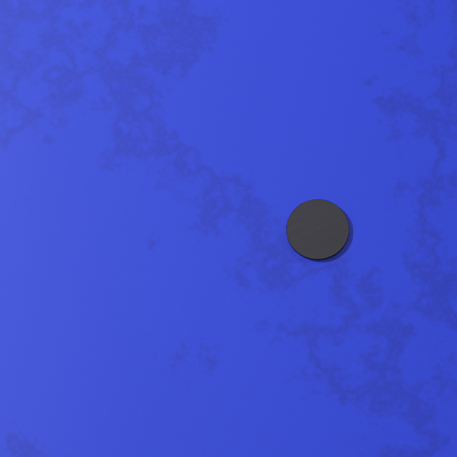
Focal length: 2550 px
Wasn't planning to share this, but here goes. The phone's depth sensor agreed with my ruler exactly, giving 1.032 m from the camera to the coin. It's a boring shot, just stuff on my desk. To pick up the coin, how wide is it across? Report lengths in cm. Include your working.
Distance = 103.2 cm (from the question)
Edges: (286, 229), (348, 229)
Size in pixels = 348 - 286 = 62 px
Real size = distance * size in pixels / focal length = 103.2 * 62 / 2550 = 2.5 cm
